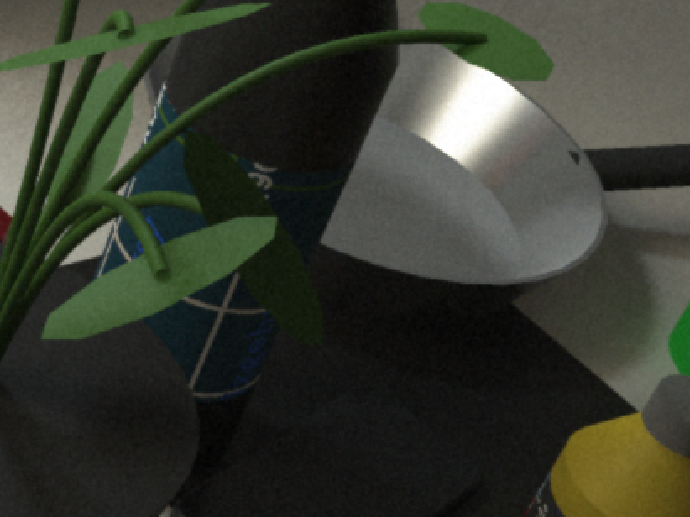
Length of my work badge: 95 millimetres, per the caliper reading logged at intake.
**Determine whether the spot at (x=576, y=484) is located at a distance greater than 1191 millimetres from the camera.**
No.

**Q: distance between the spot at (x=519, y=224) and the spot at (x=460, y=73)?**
96 millimetres.

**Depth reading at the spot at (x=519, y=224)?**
1004 millimetres.

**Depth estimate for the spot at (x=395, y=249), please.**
947 millimetres.

